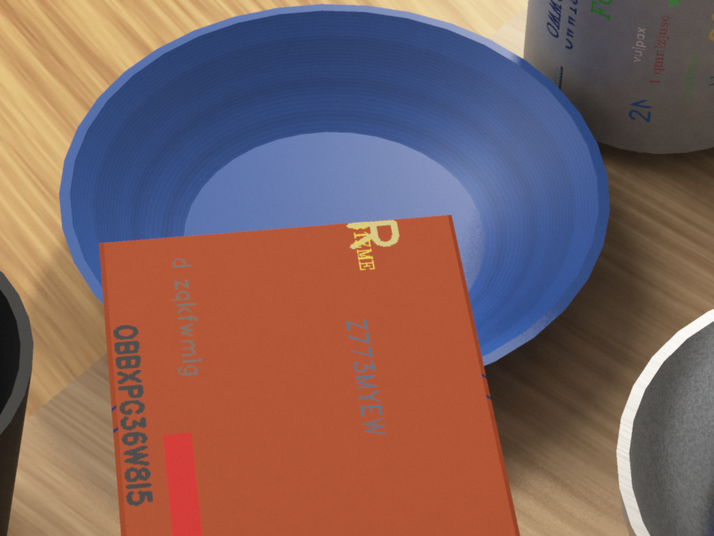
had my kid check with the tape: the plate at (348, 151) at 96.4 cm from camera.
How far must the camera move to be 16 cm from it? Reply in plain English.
That comes to 80.4 cm.
